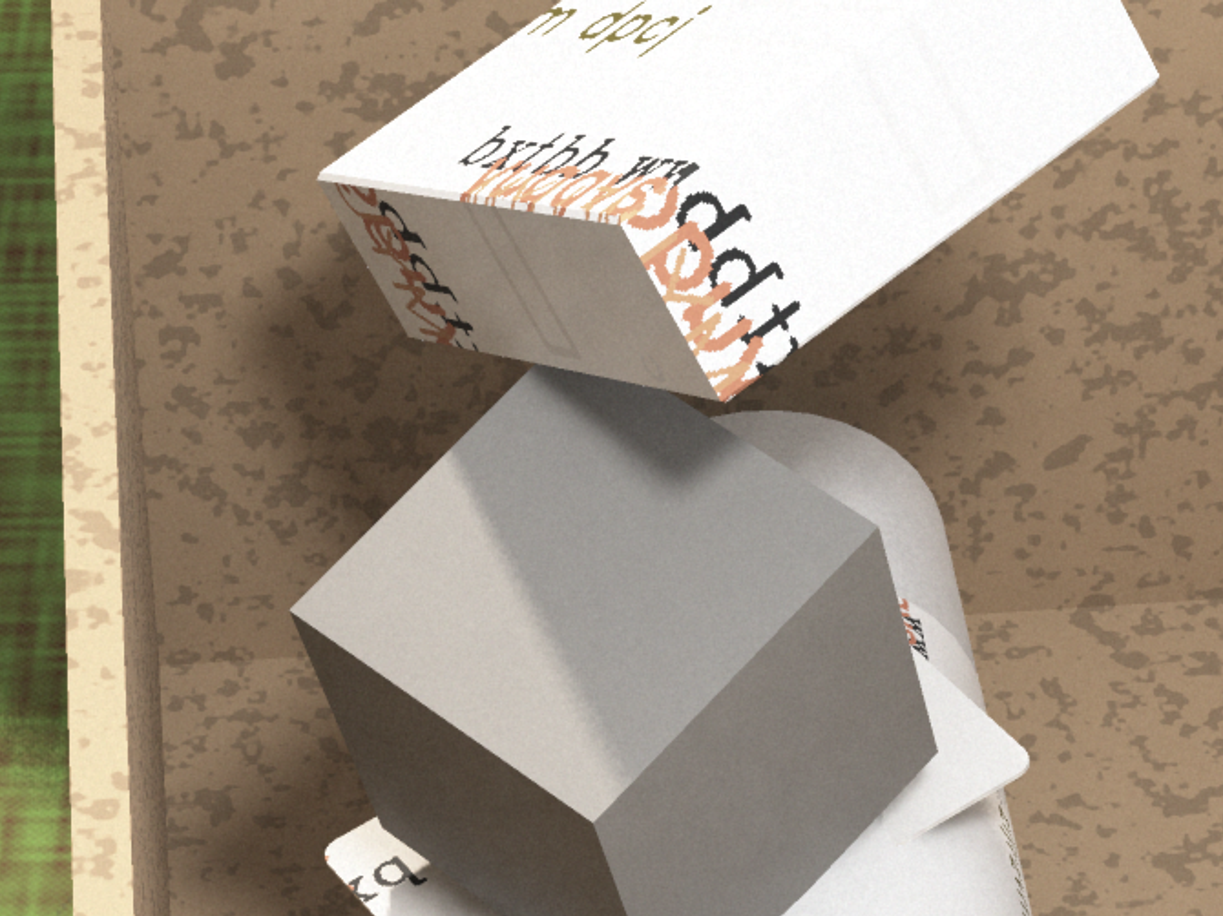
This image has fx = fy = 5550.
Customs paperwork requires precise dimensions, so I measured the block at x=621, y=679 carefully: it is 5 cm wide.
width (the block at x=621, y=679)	5 cm
